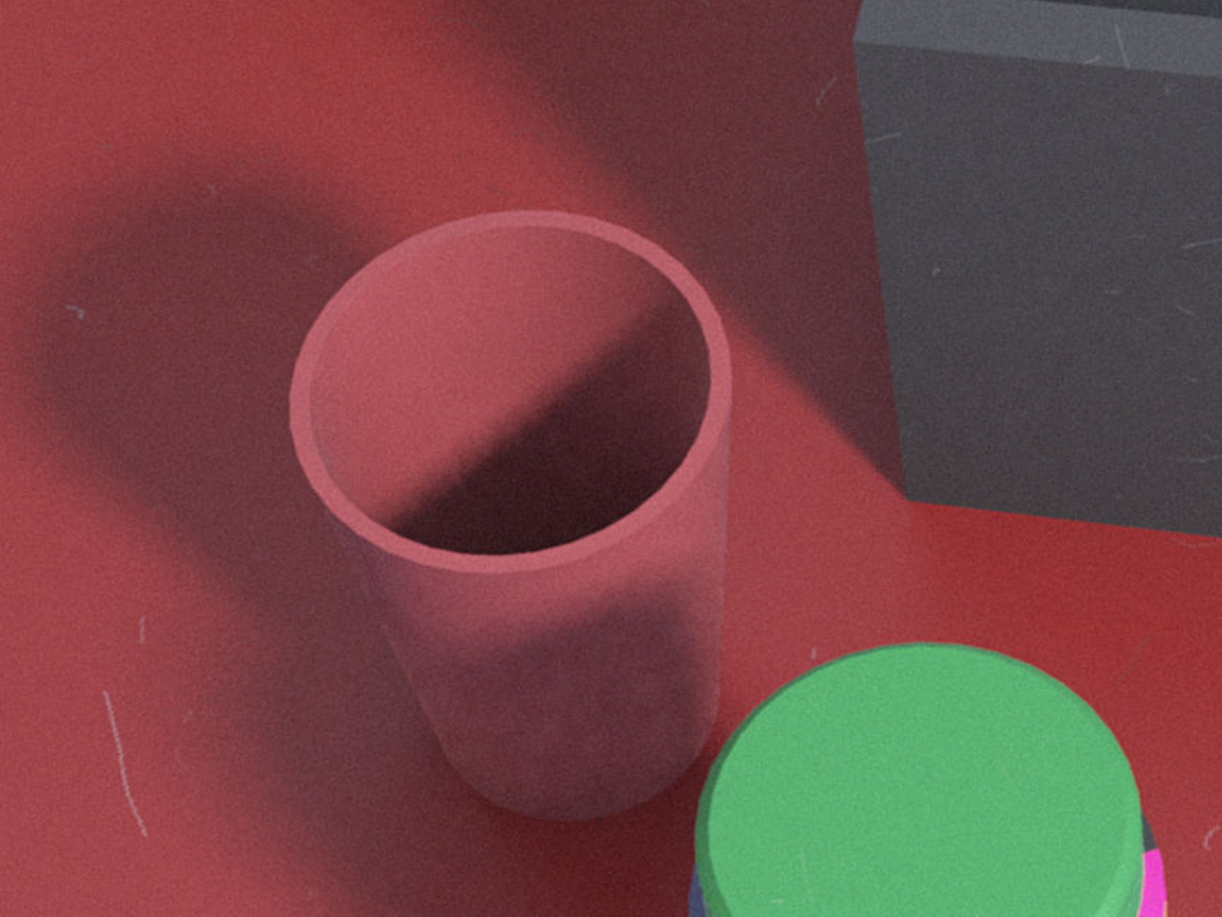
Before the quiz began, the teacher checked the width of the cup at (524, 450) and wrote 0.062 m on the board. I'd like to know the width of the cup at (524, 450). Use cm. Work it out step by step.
True span ≈ 6.2 cm, as given
So the width is 6.2 cm.
